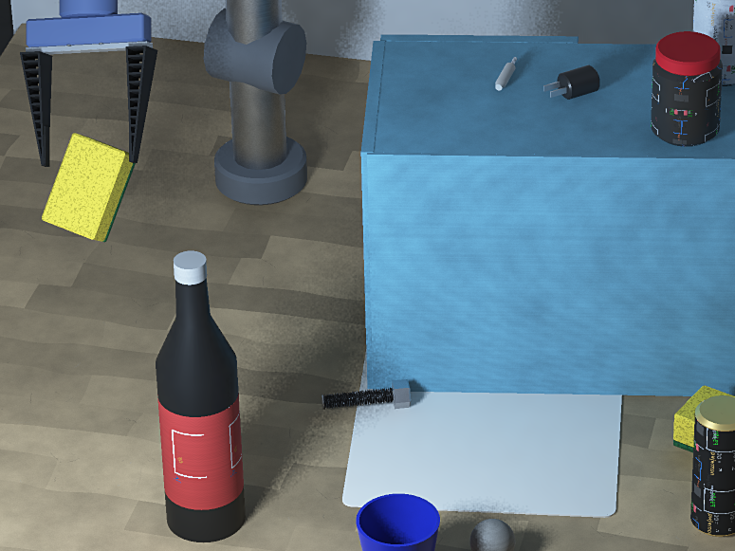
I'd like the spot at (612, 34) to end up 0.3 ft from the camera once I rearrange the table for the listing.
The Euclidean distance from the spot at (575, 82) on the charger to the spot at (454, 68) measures 0.4 ft.
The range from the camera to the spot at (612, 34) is 12.5 ft.
